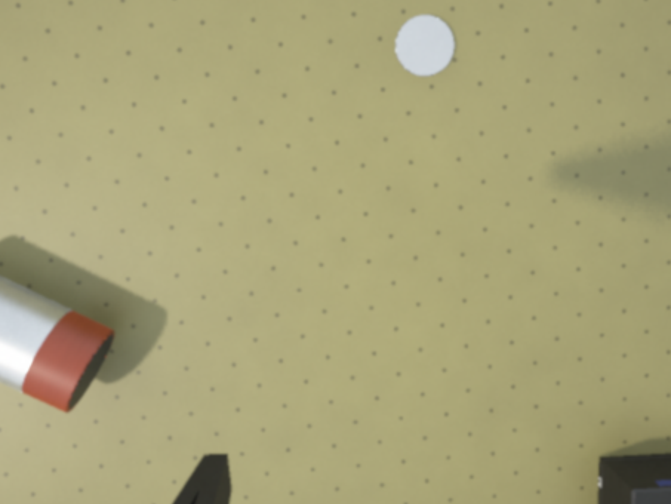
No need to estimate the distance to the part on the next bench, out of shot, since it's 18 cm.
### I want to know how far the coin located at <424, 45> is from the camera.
23.5 cm

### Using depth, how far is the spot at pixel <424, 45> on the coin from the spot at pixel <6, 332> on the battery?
18 cm

